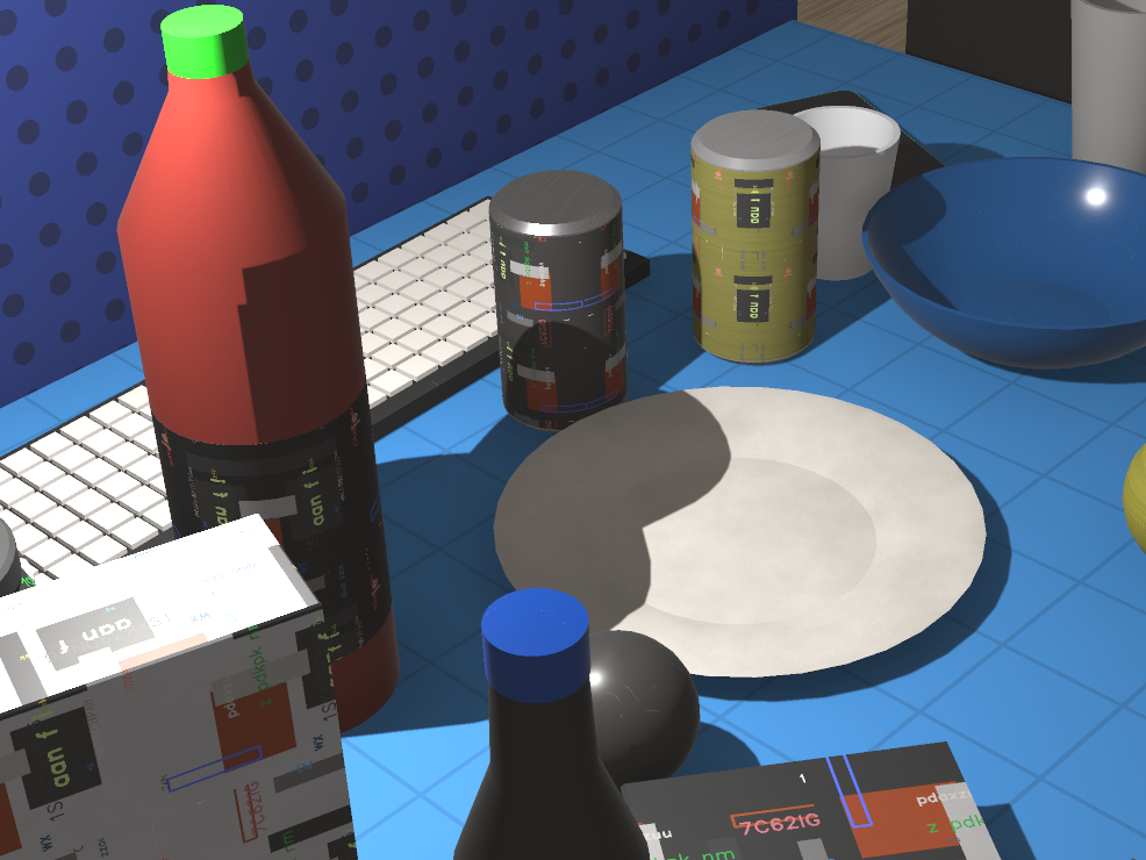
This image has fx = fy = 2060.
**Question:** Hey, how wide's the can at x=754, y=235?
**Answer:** 2.5 inches

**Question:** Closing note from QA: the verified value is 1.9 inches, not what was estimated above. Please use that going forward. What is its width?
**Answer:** 1.9 inches

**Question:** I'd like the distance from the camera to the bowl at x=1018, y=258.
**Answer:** 33.9 inches

